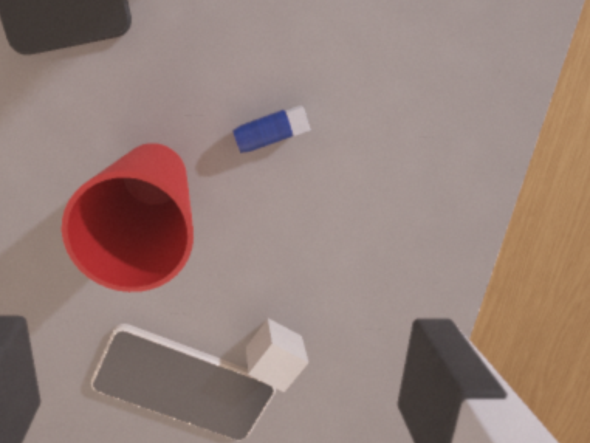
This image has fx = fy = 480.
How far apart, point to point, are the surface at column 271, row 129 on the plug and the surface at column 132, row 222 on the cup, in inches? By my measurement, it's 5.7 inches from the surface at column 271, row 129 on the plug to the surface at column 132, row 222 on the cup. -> 5.7 inches
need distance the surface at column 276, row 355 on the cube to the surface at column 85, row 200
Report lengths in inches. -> 9.8 inches
